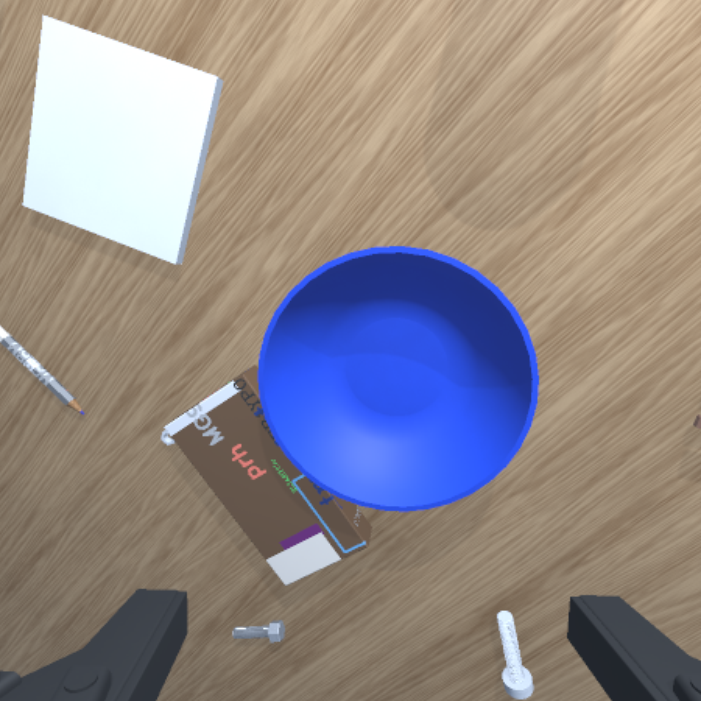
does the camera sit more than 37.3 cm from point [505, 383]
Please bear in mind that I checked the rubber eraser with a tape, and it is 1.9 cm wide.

nope

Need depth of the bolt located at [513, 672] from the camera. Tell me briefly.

The range from the camera to the bolt located at [513, 672] is 30.7 cm.

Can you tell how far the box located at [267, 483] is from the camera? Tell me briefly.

Relative to the camera, the box located at [267, 483] sits at a depth of 29 cm.

